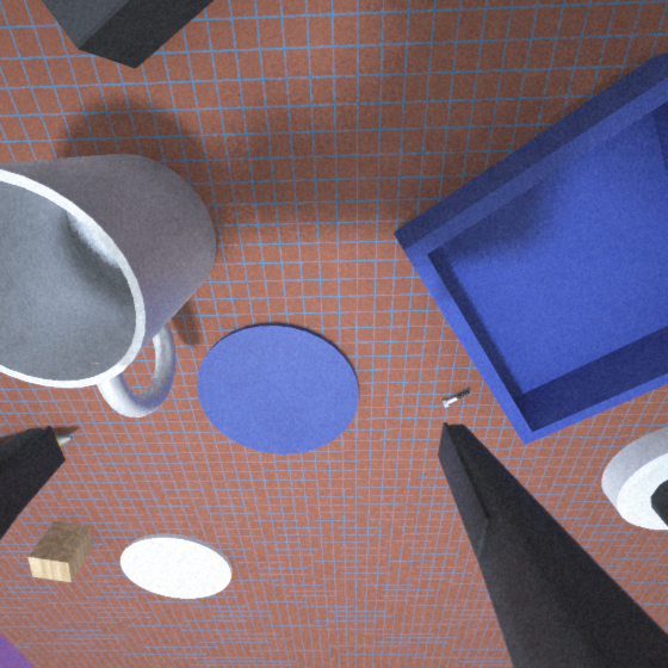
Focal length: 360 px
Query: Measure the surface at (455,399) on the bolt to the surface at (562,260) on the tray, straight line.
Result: About 3.9 inches apart.
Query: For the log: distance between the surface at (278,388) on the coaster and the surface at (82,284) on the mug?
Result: Around 4.6 inches, point to point.
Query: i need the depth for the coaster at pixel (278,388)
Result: Estimated at 8.9 inches.
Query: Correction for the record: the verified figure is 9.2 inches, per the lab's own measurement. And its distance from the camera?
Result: The depth is 9.2 inches.
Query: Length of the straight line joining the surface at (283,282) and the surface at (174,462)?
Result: 6.8 inches
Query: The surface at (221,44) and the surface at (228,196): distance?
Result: It comes to 2.4 inches.
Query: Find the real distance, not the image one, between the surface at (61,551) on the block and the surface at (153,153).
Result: 12.7 inches
